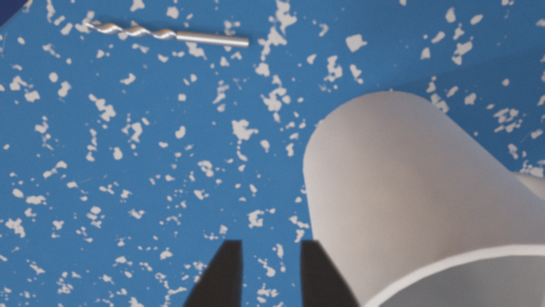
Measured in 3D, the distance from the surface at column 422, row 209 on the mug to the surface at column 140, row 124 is 0.147 meters.
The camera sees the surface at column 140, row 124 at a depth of 0.193 meters.
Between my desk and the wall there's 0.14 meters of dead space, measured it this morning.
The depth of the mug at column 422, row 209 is 0.104 meters.
